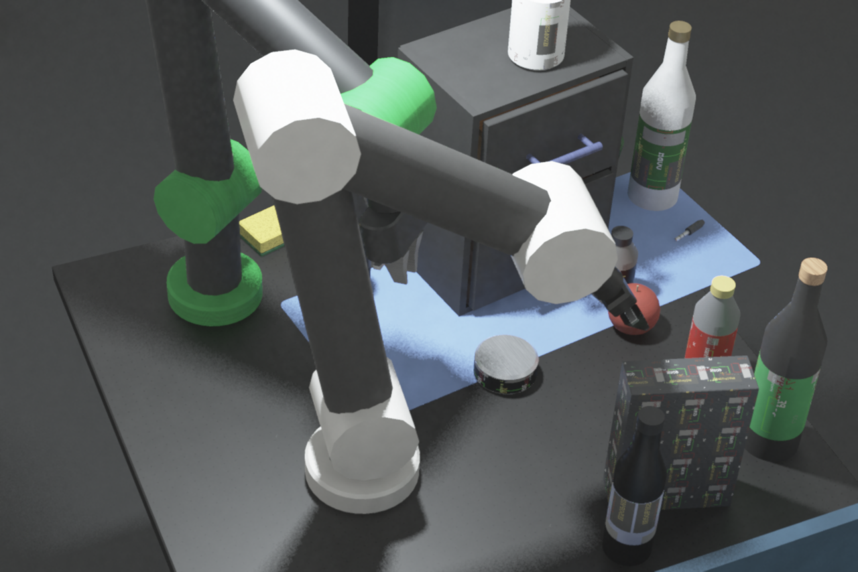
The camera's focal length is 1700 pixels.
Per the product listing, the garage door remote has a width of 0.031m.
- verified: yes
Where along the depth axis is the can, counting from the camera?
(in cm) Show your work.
True size ≈ 8.4 cm
Edge pixels: (474, 364), (537, 364)
Size in pixels = 537 − 474 = 63 px
Depth = focal length × true size / size in pixels = 1700 × 8.4 / 63 = 226.7 cm
